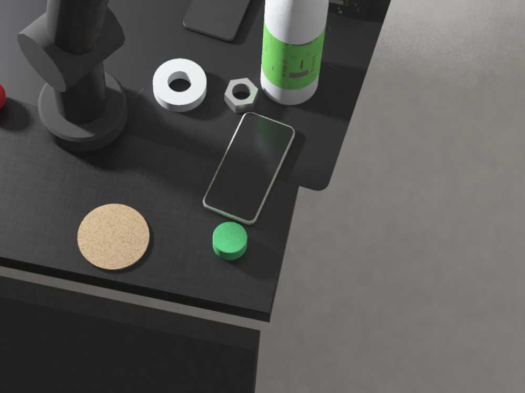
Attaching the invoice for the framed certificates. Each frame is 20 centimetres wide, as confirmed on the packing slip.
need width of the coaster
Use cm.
9 centimetres

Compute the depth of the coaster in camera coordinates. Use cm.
174 centimetres

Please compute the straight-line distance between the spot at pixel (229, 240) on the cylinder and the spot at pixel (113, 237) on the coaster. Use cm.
15 centimetres

